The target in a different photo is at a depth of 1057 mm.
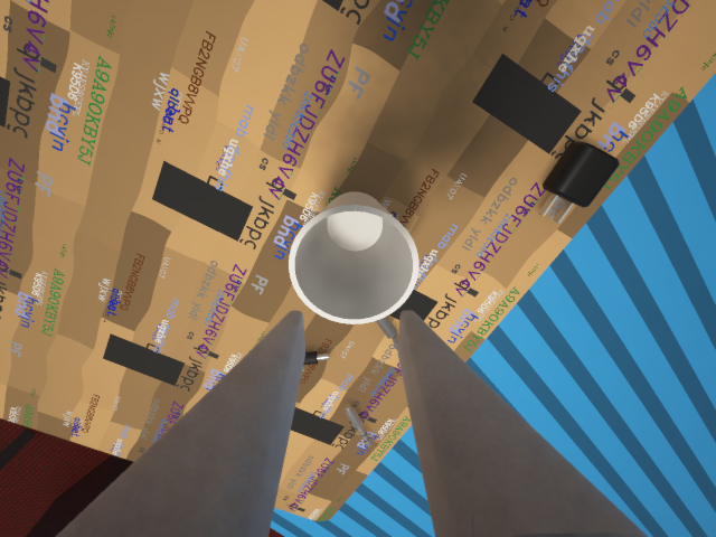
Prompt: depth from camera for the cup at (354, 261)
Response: 234 mm

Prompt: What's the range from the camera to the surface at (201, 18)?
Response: 192 mm

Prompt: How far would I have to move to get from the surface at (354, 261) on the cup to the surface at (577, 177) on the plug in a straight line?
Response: 151 mm

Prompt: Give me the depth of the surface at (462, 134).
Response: 218 mm

